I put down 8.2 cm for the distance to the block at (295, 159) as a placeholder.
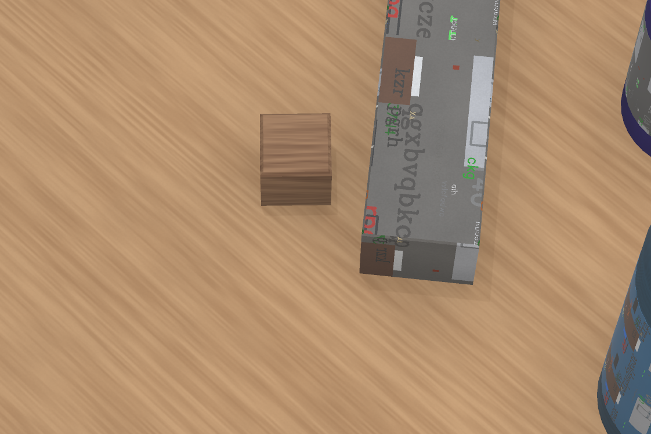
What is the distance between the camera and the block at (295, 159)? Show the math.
Physical size ≈ 2.9 cm
Edges: (260, 159), (330, 159)
Size in the image = 330 - 260 = 70 px
Focal length ≈ 2150 px
Distance = focal length * physical size / size in the image = 2150 * 2.9 / 70 = 89.1 cm
